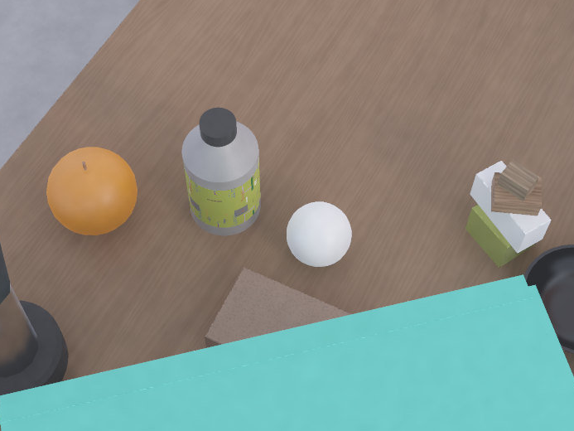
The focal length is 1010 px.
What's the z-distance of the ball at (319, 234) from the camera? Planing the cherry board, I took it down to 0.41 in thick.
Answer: 33.5 in
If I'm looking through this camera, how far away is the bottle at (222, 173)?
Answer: 32.7 in
